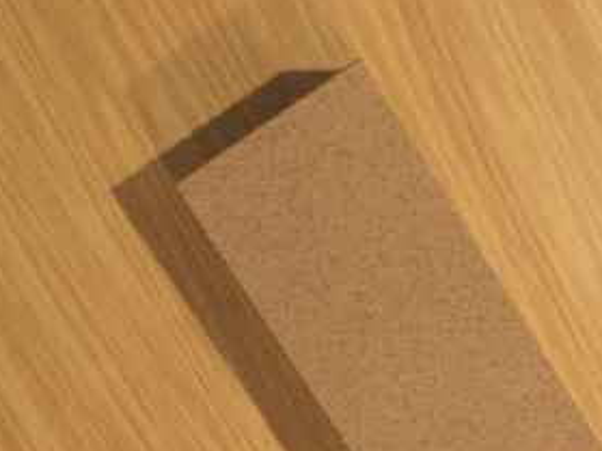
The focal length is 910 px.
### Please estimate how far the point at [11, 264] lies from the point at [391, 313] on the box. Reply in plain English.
The straight-line distance between the point at [391, 313] on the box and the point at [11, 264] is 16.2 cm.

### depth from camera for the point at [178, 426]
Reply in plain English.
The camera is separated from the point at [178, 426] by 37.7 cm.

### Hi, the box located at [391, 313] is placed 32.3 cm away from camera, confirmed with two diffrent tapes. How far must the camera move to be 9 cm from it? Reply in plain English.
That would be 23.3 cm.

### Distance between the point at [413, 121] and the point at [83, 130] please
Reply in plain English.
Measured in 3D, the distance from the point at [413, 121] to the point at [83, 130] is 13 cm.

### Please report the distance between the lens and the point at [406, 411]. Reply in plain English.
Along the camera's viewing axis, the point at [406, 411] is 32.4 cm out.

